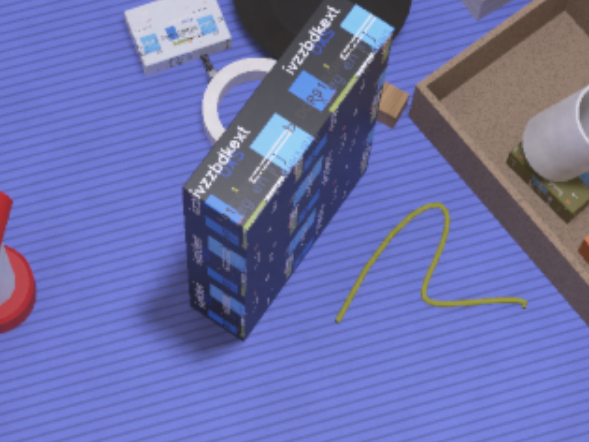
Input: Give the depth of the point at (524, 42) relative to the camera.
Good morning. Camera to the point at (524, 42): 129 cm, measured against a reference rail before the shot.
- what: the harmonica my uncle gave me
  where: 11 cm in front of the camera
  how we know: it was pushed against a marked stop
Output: 129 cm
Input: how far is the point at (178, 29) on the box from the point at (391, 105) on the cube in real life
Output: 16 cm
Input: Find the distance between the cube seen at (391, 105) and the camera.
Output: 125 cm
